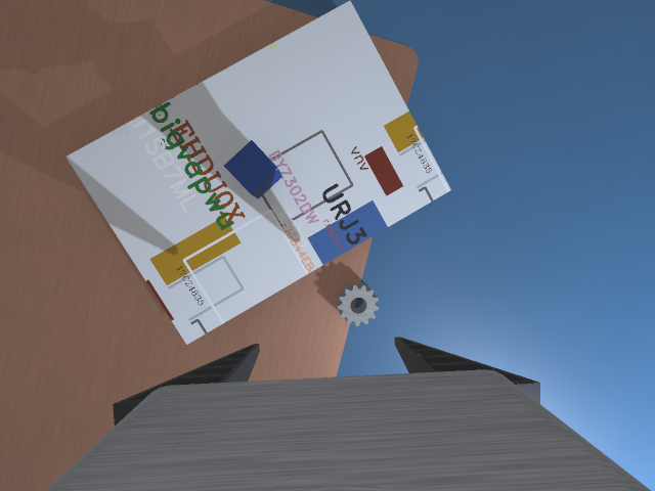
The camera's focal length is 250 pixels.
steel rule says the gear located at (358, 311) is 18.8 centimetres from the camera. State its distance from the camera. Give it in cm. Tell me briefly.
The depth is 18.8 centimetres.
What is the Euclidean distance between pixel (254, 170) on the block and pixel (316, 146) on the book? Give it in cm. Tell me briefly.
I get 4.9 centimetres.
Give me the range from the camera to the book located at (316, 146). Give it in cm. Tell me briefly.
The depth is 17.3 centimetres.
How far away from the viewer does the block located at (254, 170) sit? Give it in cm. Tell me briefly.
That's 14.9 centimetres.
